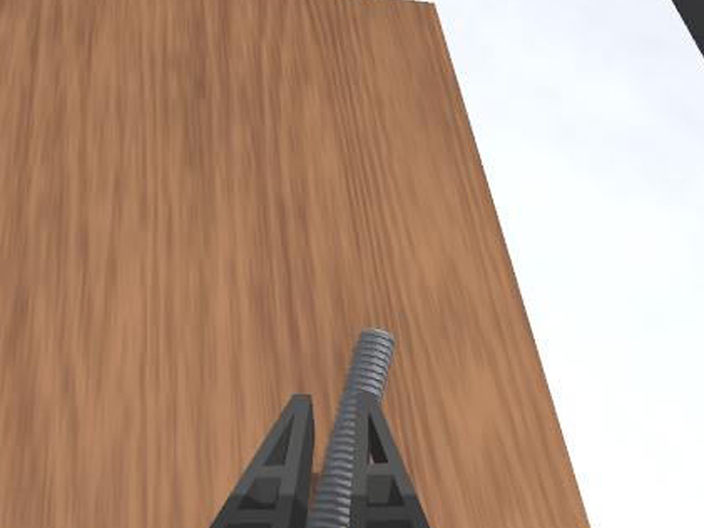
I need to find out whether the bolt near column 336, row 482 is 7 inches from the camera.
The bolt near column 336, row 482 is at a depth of 6 inches.
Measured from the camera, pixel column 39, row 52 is 9 inches away.
